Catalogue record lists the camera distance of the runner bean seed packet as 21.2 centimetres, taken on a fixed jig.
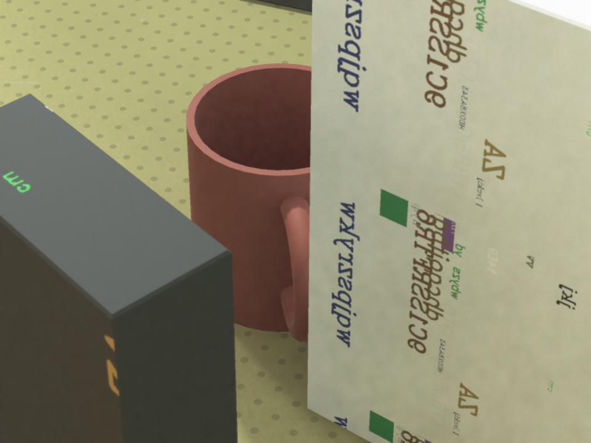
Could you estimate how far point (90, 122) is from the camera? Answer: 70.3 centimetres
